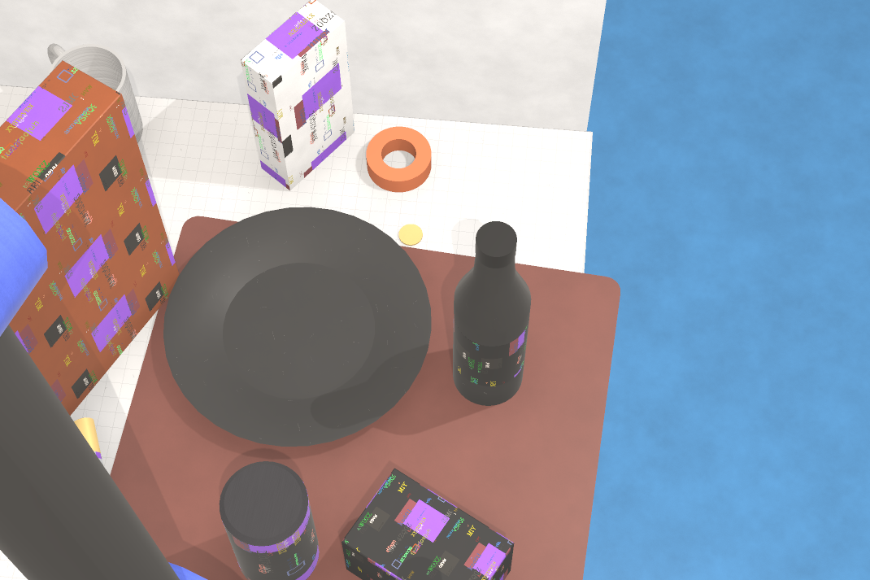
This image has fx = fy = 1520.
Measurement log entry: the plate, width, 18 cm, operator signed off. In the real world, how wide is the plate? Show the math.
Real span = 18.0 cm (from the question)
Answer: 18.0 cm
